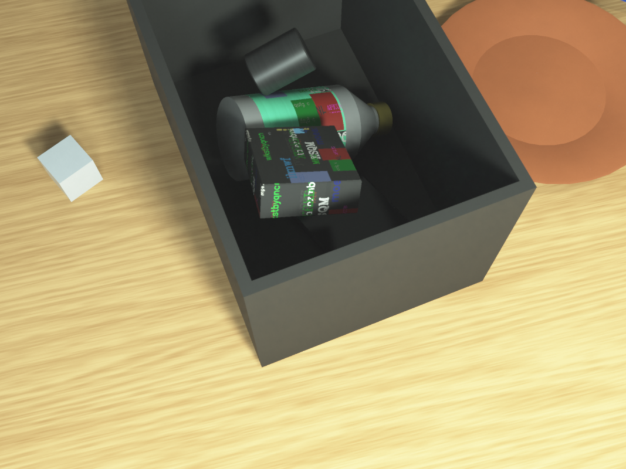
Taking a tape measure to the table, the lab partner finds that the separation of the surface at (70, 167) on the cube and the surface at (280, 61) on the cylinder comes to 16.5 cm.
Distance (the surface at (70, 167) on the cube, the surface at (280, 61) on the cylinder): 16.5 cm
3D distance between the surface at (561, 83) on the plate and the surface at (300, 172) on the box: 25.9 cm
